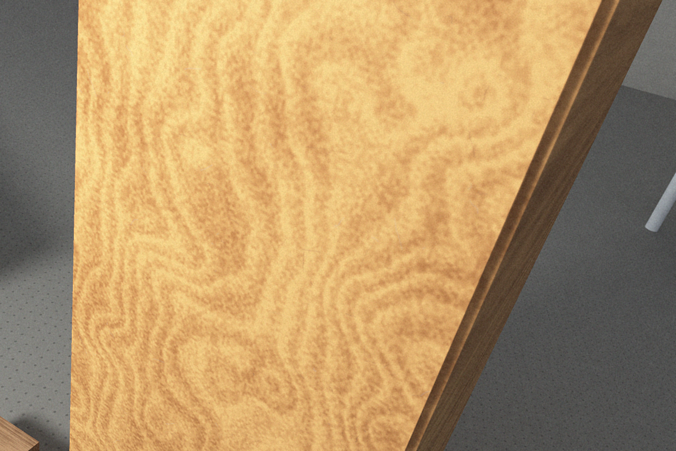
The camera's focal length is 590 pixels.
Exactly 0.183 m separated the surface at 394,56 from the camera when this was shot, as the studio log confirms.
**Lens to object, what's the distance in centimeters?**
18.3 cm

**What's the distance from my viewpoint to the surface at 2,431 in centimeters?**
around 52 cm

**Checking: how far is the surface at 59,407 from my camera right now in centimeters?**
around 61.3 cm

